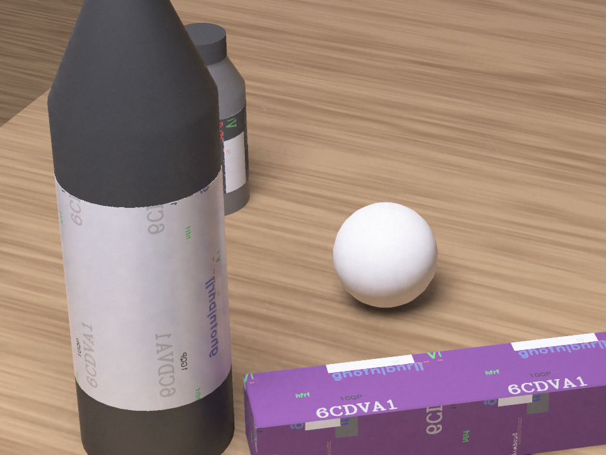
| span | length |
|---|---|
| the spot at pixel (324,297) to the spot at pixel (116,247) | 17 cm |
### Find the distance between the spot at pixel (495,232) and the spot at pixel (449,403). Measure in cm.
17.1 cm.

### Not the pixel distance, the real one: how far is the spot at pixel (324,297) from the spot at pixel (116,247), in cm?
17 cm.

